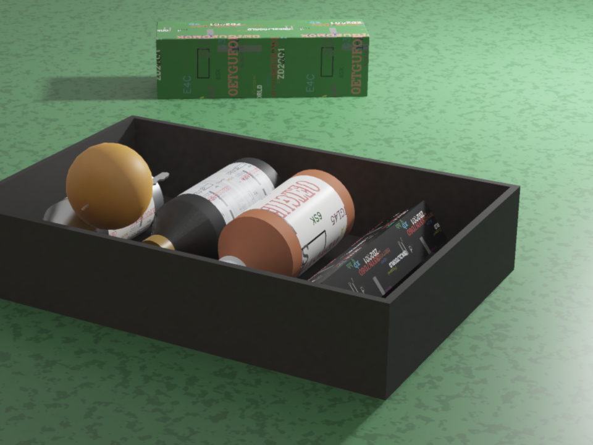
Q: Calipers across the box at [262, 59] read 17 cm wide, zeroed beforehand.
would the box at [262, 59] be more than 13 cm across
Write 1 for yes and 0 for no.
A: 1
